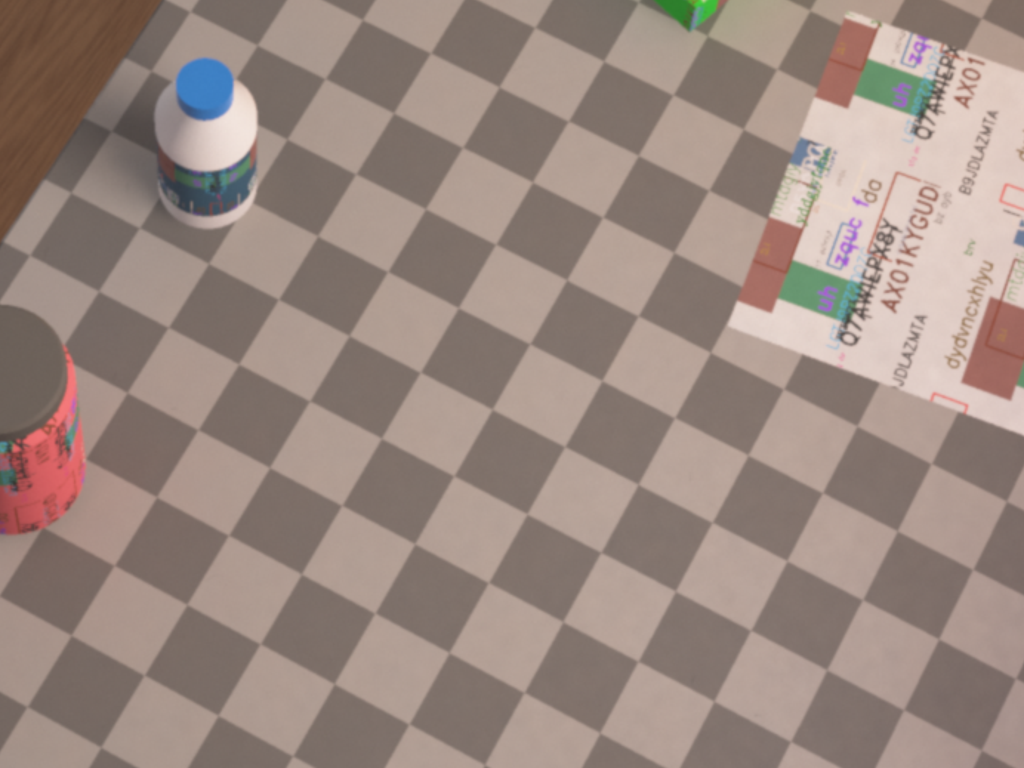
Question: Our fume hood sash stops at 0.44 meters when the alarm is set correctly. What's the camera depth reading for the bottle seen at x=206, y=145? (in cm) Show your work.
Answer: True size ≈ 5.2 cm
Endpoints: (156, 142), (256, 142)
Apparent size = 256 - 156 = 100 px
Focal length ≈ 3340 px
Distance from the camera = focal length * true size / apparent size = 3340 * 5.2 / 100 = 173.7 cm
